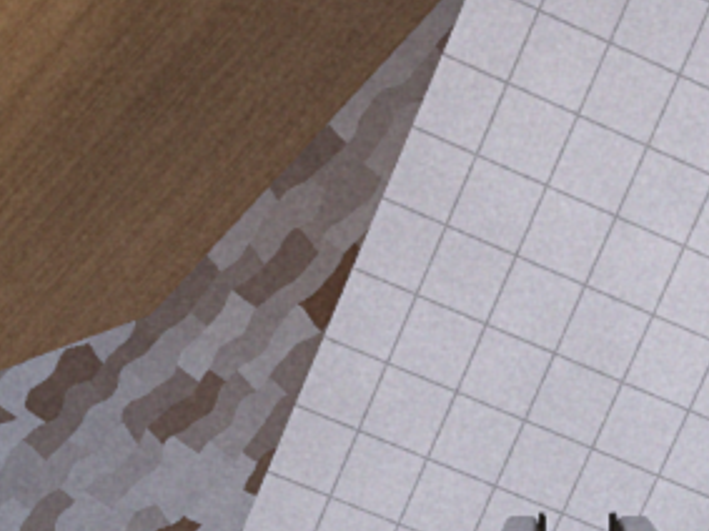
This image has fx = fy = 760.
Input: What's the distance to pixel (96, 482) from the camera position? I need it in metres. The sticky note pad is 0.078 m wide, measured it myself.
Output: Close to 1.165 m.
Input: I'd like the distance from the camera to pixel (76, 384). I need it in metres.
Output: Its depth is about 1.156 m.
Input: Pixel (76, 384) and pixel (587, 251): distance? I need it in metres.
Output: I'd say 1.046 m.
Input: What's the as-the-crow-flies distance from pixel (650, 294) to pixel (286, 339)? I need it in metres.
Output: They're about 0.902 m apart.
